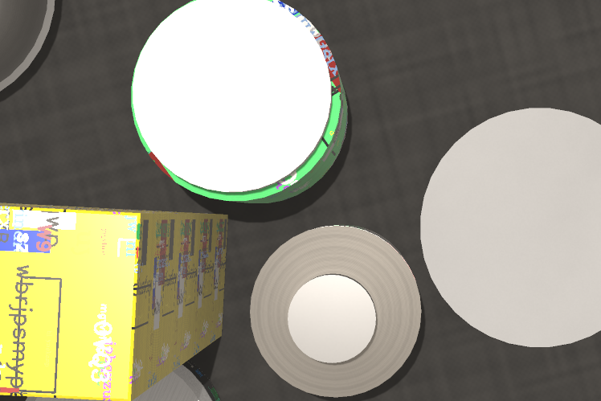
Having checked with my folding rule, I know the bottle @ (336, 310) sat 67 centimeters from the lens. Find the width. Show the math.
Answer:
Depth ≈ 67.0 cm, as given
Edge pixels: (253, 334), (417, 289)
Apparent size = √((417 − 253)² + (334 − 289)²) = 170 px
Focal length ≈ 1840 px
Actual size = depth × apparent size ÷ focal length = 67.0 × 170 ÷ 1840 = 6.2 cm
